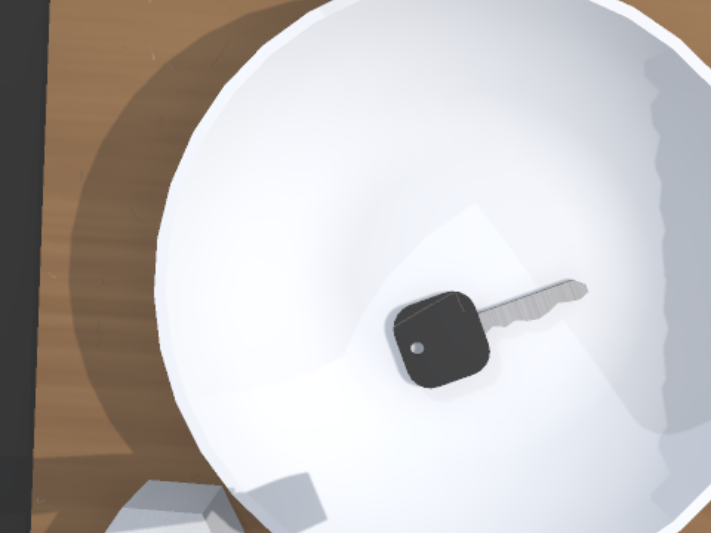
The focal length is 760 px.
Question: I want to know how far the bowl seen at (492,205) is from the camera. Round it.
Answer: 22 centimetres from the camera.

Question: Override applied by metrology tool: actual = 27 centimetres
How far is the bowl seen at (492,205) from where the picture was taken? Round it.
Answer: From what you told me, 27 centimetres.

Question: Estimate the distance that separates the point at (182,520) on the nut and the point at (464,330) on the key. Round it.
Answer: I get 12 centimetres.

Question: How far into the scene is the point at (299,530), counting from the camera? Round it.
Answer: The camera is 25 centimetres from the point at (299,530).

